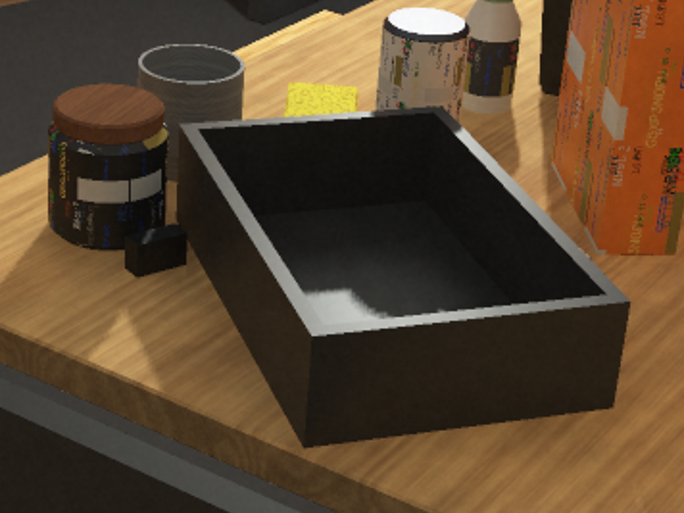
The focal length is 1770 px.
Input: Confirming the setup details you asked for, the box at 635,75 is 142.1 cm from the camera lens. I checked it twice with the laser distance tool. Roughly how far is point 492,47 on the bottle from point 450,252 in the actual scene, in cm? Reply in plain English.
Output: I get 32.4 cm.
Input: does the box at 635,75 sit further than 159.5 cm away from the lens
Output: No
